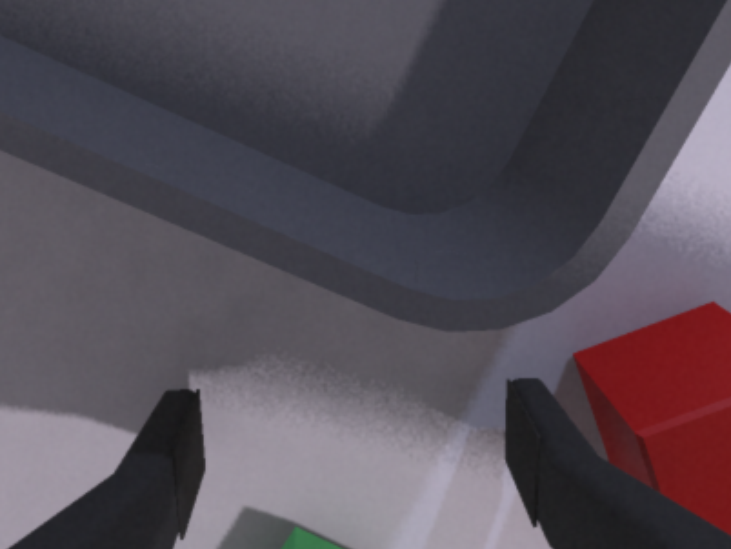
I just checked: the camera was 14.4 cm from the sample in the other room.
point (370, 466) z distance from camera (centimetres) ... 16.1
